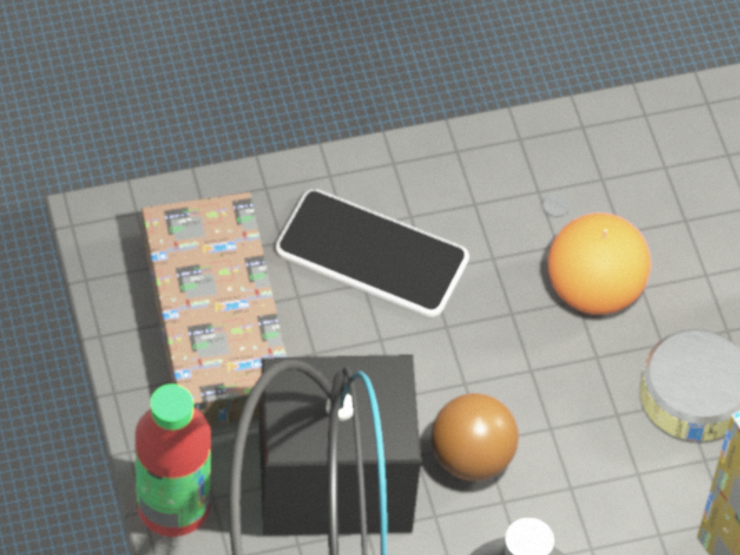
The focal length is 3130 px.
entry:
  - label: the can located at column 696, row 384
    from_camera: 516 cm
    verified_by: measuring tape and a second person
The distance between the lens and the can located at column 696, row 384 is 516 cm.
